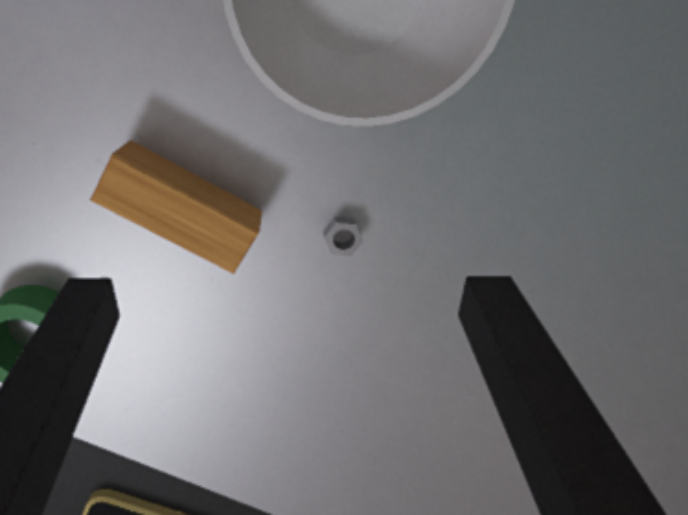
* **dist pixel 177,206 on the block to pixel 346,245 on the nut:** 82 millimeters
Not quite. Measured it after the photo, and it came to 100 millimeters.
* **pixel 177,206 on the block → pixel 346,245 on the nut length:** 100 millimeters
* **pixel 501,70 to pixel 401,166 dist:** 71 millimeters
